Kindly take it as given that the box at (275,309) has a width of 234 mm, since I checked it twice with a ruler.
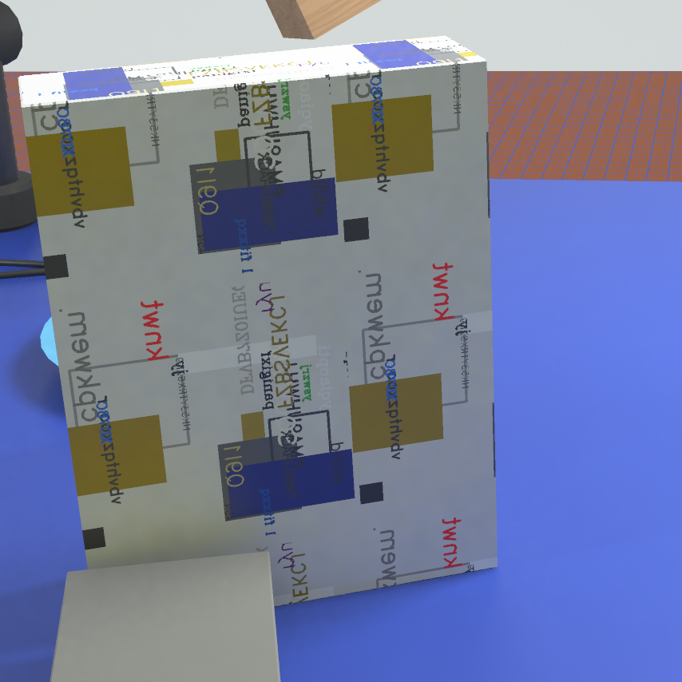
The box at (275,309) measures 234 mm across.
